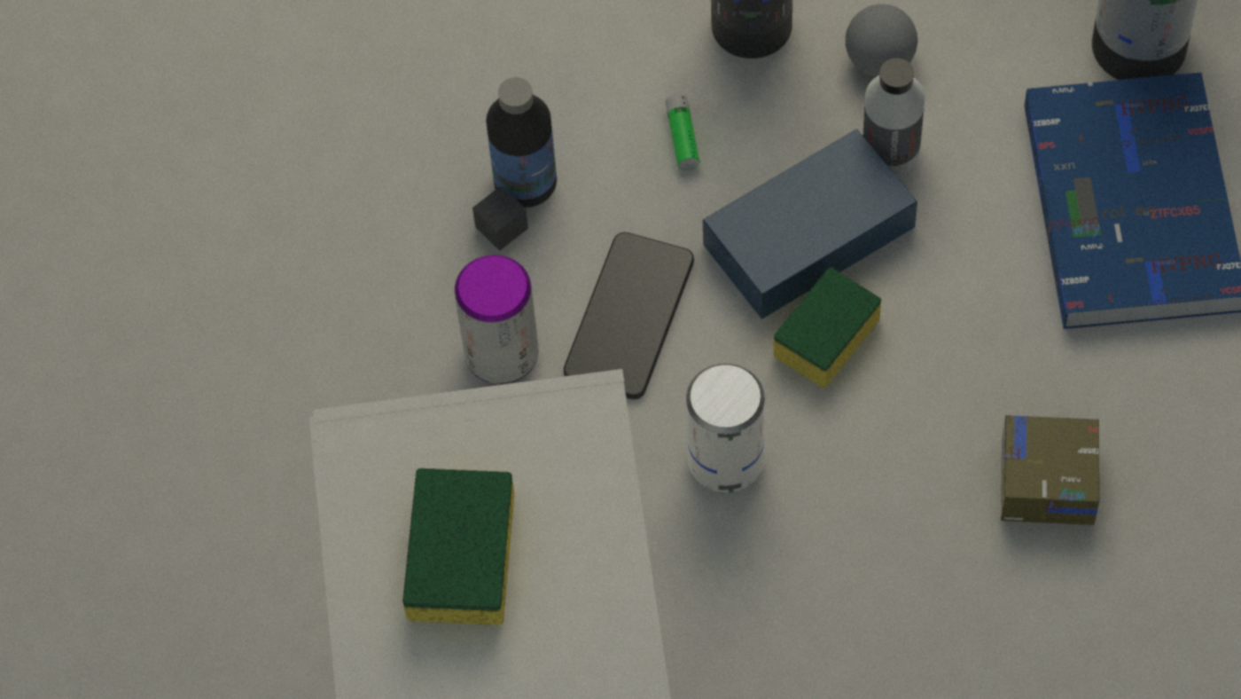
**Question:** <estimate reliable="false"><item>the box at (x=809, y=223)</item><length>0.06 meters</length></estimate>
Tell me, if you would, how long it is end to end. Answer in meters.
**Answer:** 0.17 meters

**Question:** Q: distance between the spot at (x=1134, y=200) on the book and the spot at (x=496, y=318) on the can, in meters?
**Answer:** 0.59 meters

